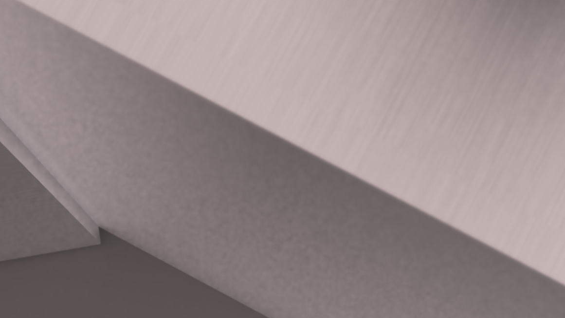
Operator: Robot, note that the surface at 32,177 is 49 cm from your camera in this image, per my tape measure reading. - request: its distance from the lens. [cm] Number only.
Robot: 49
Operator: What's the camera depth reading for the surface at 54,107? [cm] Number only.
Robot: 34.8
